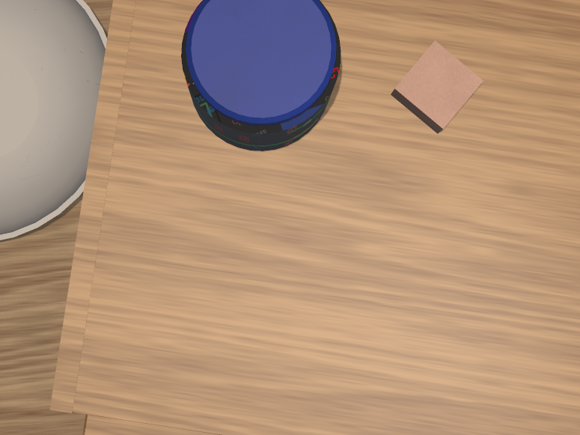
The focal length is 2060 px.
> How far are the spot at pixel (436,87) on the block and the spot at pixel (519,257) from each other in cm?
8.4
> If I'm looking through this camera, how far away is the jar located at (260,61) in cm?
76.6
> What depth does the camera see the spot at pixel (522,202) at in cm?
88.7
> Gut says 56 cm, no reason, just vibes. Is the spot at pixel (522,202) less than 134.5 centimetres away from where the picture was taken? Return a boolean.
True
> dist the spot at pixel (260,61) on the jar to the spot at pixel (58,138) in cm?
44.2
